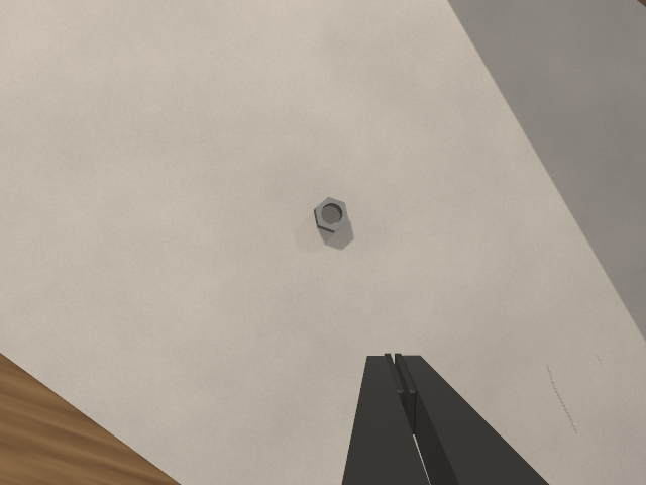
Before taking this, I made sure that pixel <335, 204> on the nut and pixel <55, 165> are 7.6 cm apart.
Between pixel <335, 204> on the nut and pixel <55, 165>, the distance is 7.6 cm.
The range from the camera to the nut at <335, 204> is 12.7 cm.
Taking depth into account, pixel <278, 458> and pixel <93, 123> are 10.3 cm apart.
